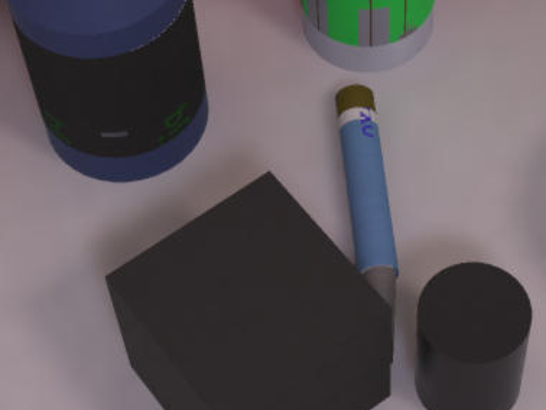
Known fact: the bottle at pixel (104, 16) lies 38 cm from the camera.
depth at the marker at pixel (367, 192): 41.8 cm
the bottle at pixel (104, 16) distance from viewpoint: 38 cm
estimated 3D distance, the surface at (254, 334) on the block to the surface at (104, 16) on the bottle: 8.2 cm
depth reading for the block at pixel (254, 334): 35.9 cm
